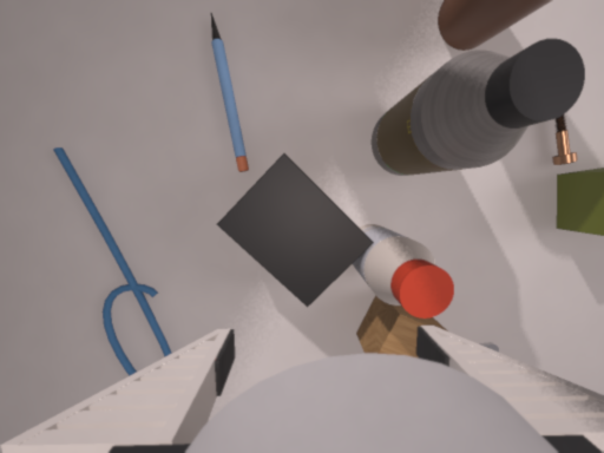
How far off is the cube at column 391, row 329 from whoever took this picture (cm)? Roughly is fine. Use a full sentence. The depth of the cube at column 391, row 329 is 20 centimetres.
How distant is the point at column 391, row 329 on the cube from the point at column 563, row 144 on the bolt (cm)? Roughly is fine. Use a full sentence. Between the point at column 563, row 144 on the bolt and the point at column 391, row 329 on the cube, the distance is 22 centimetres.
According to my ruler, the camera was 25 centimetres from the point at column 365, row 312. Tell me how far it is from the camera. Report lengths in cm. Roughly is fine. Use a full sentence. The point at column 365, row 312 sits 25 centimetres from the camera.
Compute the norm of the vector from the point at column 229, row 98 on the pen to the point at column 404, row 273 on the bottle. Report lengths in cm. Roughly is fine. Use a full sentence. The segment joining the point at column 229, row 98 on the pen and the point at column 404, row 273 on the bottle has a length of 19 centimetres.
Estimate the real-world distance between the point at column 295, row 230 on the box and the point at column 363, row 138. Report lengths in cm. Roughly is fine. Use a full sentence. The direct distance between the point at column 295, row 230 on the box and the point at column 363, row 138 works out to 11 centimetres.
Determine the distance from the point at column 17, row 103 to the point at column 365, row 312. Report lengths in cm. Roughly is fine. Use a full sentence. Going straight from the point at column 17, row 103 to the point at column 365, row 312 covers 36 centimetres.
